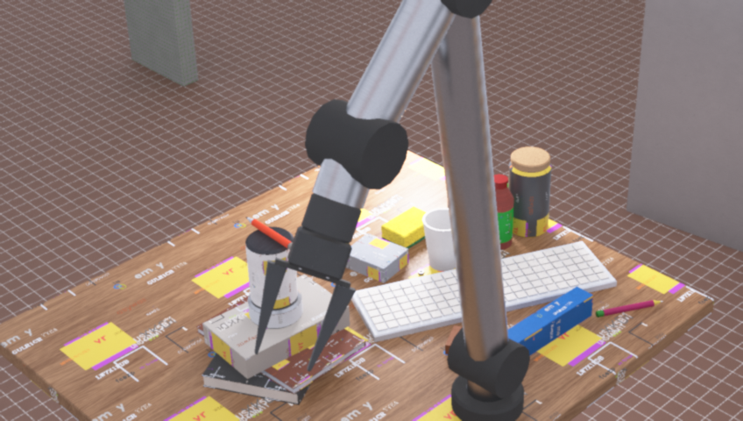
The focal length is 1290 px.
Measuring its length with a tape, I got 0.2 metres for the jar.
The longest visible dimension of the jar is 0.2 metres.
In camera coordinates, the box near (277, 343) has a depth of 2.43 metres.
